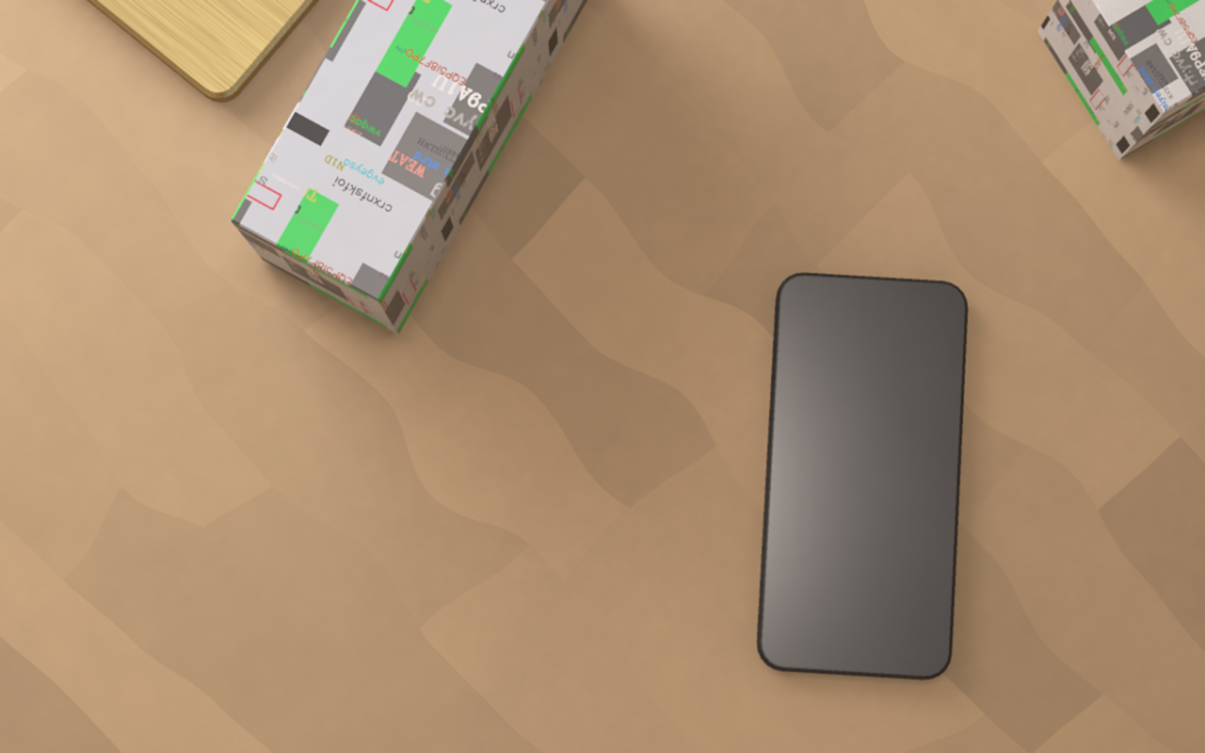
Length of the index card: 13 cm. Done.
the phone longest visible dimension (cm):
16
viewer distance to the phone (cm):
108.5
